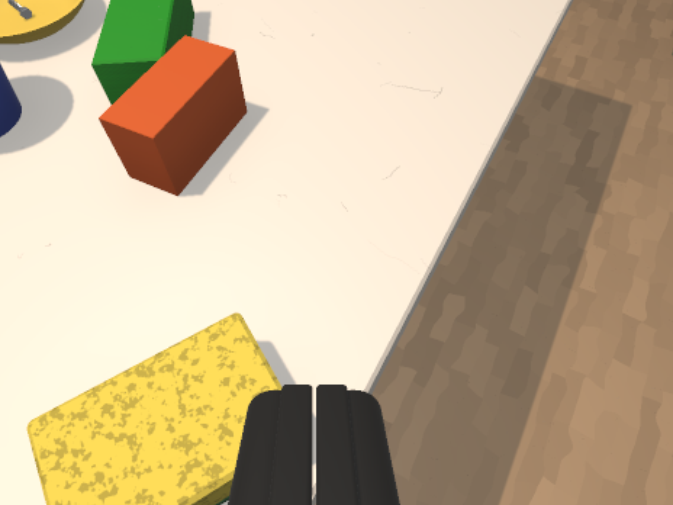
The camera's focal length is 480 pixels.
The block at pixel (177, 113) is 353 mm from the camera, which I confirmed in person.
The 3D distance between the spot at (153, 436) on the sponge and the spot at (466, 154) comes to 321 mm.
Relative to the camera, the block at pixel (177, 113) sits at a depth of 353 mm.
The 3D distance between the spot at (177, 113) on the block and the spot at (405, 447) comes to 1090 mm.
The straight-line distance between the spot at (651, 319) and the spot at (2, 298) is 1575 mm.
